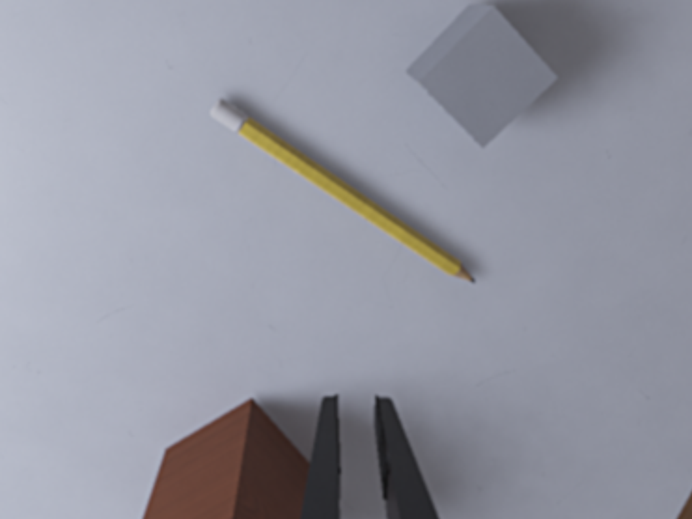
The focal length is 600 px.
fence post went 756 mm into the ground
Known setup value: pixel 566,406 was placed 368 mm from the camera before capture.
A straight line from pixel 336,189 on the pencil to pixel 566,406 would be 197 mm long.
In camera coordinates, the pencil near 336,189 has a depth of 295 mm.
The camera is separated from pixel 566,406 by 368 mm.
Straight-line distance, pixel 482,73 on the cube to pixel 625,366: 208 mm.
